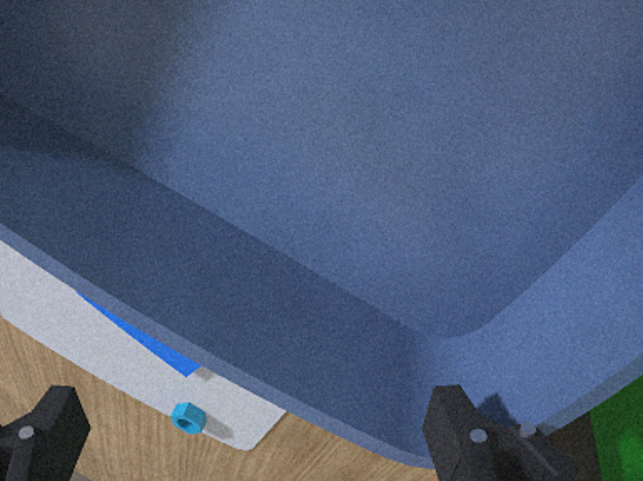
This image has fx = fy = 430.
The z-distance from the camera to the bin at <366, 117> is 12.7 cm.
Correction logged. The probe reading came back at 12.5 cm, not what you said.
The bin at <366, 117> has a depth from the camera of 12.5 cm.
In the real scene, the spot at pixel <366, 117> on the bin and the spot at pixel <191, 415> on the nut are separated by 19.5 cm, point to point.
